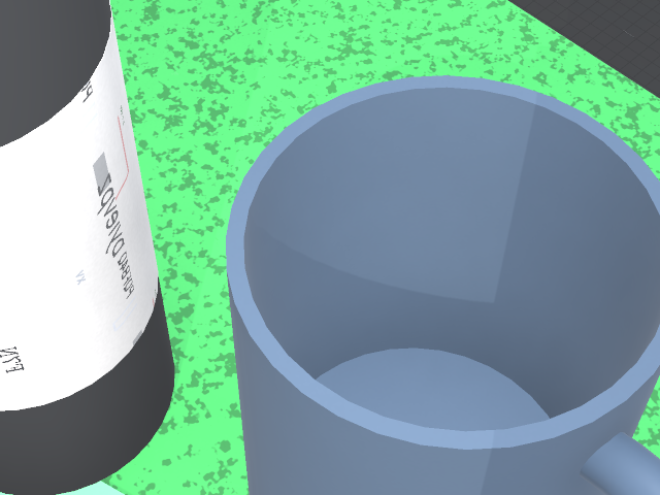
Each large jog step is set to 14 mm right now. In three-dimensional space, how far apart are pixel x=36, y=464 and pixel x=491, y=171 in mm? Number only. 115
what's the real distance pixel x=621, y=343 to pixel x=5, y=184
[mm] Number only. 117
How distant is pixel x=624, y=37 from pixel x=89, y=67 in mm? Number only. 1464
